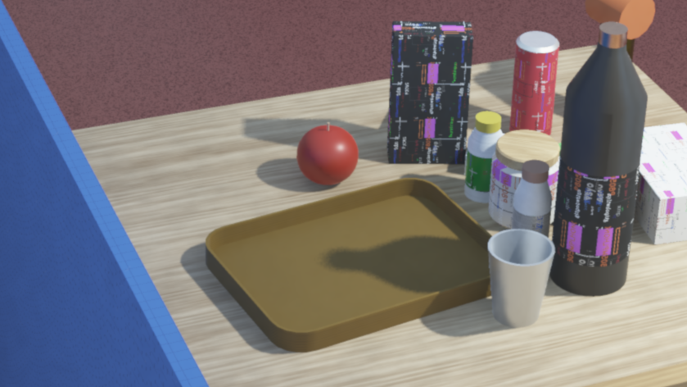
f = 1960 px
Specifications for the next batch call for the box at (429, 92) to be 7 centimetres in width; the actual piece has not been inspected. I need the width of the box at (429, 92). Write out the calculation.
Depth ≈ 235.3 cm
Endpoints: (390, 91), (469, 94)
Size in the image = √((469 - 390)² + (94 - 91)²) = 79 px
Physical size = depth · size in the image / focal length = 235.3 · 79 / 1960 = 9.5 cm
